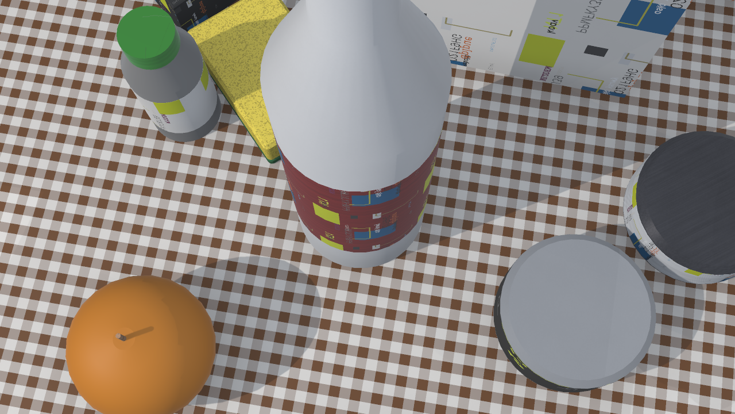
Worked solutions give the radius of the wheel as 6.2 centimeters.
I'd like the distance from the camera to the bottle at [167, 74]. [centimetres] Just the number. 45.4
